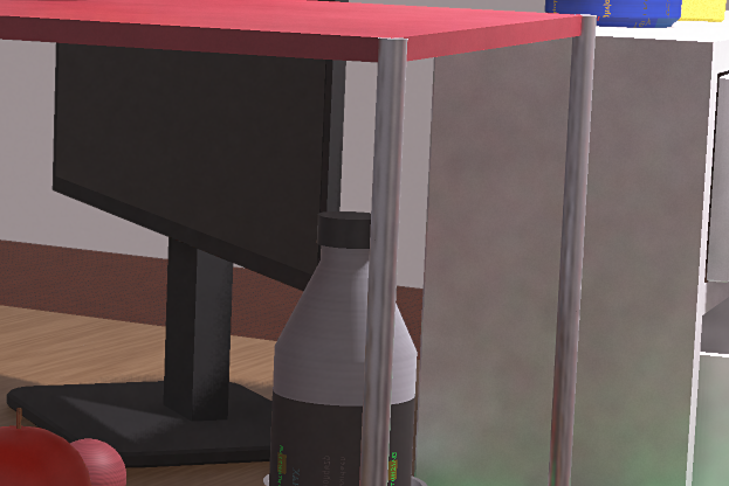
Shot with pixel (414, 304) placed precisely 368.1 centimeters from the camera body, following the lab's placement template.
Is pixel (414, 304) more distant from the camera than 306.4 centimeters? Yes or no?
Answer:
Yes.
